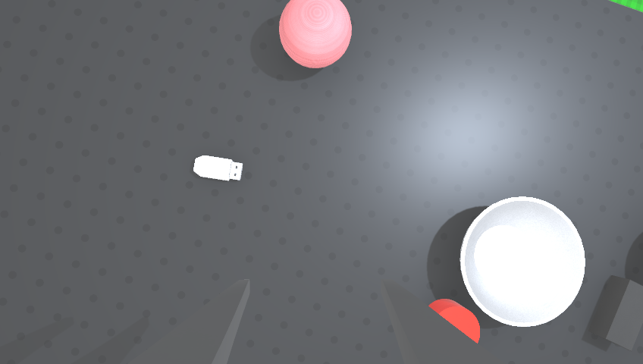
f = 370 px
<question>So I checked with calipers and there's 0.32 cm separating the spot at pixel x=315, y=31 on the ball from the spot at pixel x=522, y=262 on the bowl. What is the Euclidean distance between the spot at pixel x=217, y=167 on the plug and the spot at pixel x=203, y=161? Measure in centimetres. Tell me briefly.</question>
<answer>I'd say 1.3 cm.</answer>
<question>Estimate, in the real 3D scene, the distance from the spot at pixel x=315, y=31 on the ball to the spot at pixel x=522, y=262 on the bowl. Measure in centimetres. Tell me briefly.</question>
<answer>I think there's been a mix-up: it looks like 25.6 cm, not 0.32 cm.</answer>
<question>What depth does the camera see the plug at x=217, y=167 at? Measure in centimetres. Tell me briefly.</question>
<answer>30.2 cm.</answer>
